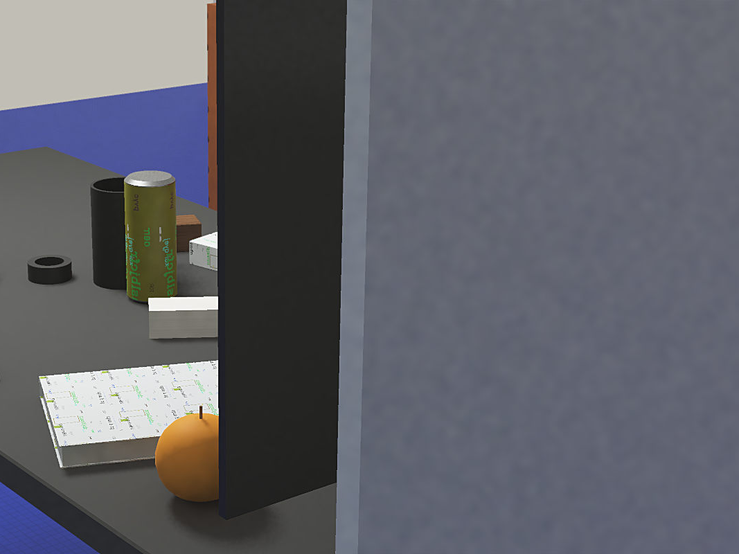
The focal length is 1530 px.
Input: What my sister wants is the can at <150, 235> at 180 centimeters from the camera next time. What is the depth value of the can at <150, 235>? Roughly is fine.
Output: 158 centimeters.
